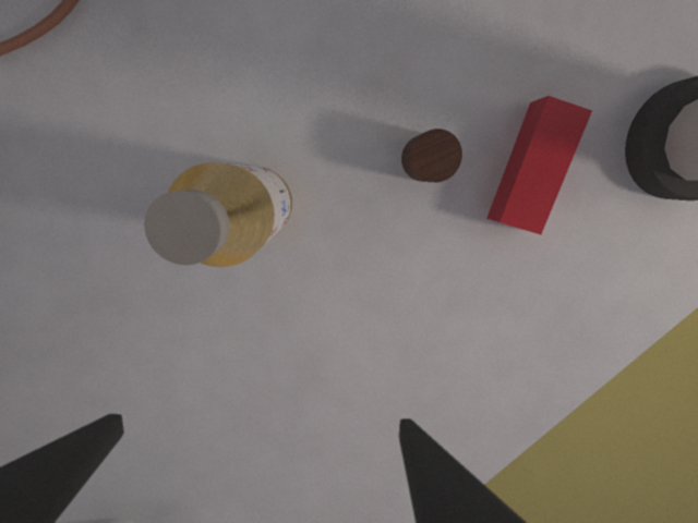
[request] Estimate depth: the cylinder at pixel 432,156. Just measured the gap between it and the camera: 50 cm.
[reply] 50 cm
